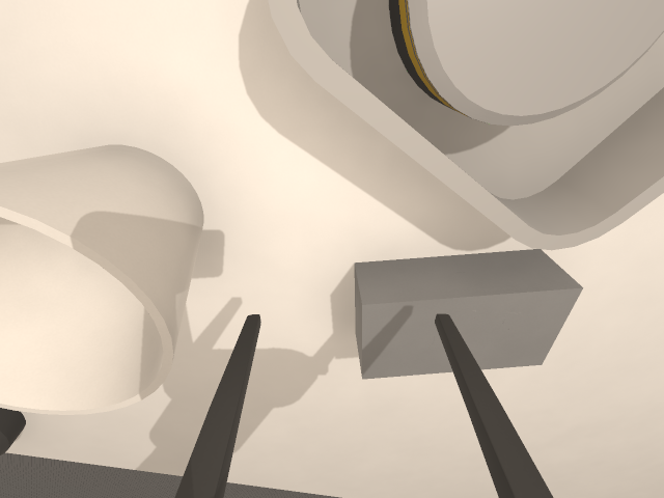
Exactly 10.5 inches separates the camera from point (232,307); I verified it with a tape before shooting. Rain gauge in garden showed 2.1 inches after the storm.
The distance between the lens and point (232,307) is 10.5 inches.
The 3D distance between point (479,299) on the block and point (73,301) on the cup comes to 10.3 inches.
